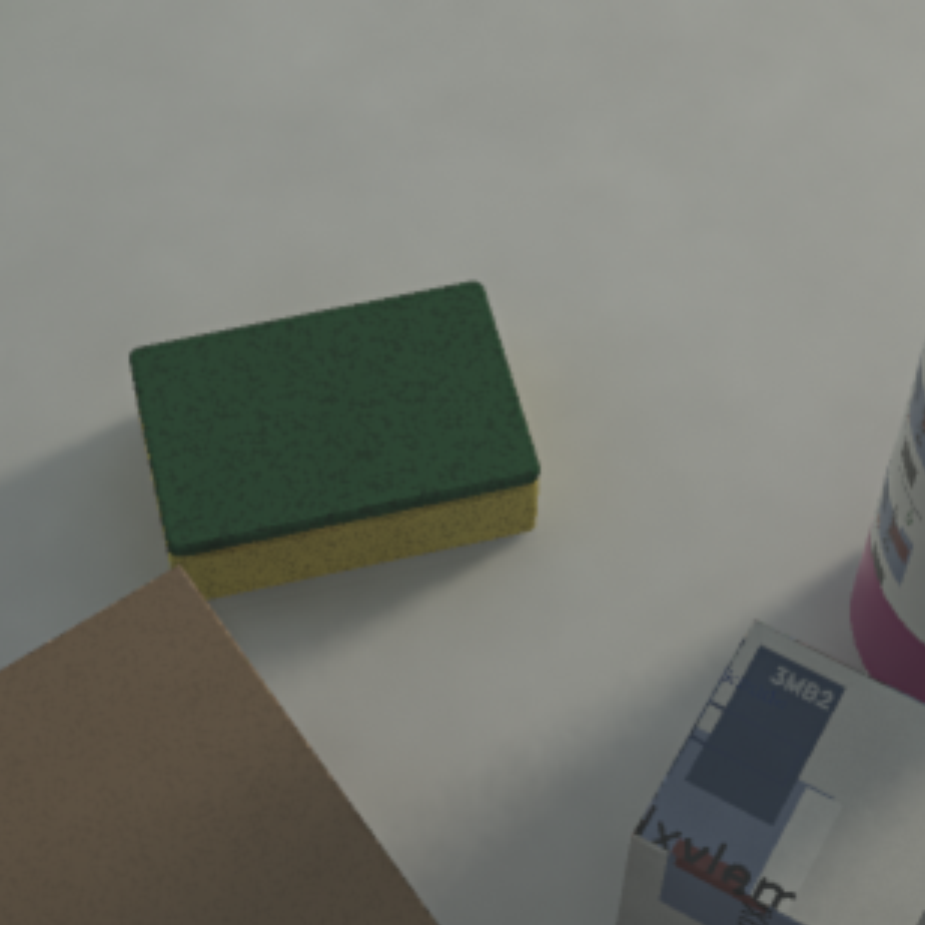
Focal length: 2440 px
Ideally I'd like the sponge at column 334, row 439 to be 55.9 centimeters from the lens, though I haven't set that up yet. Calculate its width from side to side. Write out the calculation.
Depth ≈ 68.6 cm
Opposite edges: (314, 314), (364, 565)
Apparent size = √((364 − 314)² + (565 − 314)²) = 256 px
True size = depth × apparent size ÷ focal length = 68.6 × 256 ÷ 2440 = 7.2 cm
